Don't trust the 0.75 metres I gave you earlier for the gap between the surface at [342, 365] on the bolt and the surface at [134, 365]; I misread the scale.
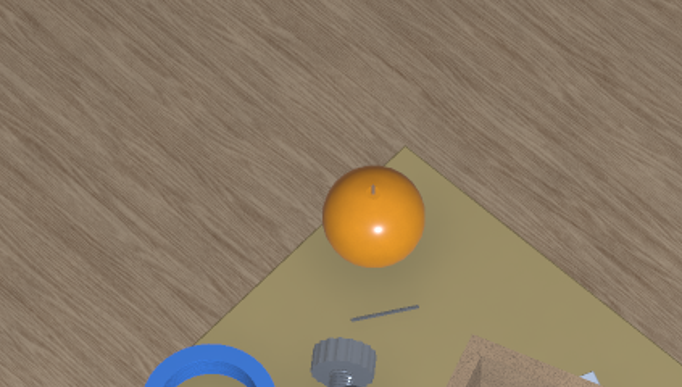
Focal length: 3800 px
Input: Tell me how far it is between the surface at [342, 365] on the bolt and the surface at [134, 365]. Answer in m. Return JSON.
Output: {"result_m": 0.83}
